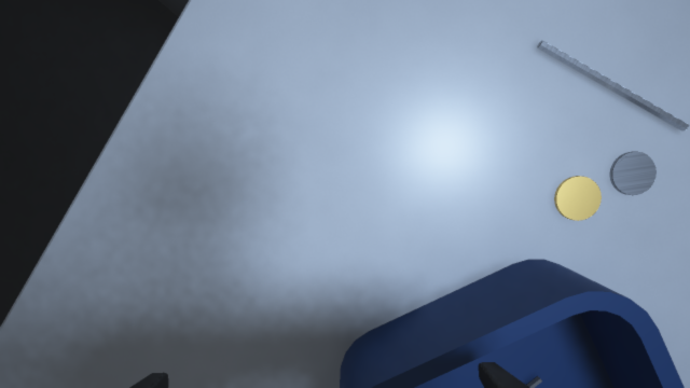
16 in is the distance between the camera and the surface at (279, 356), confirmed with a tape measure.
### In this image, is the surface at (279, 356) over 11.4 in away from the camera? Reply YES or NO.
YES

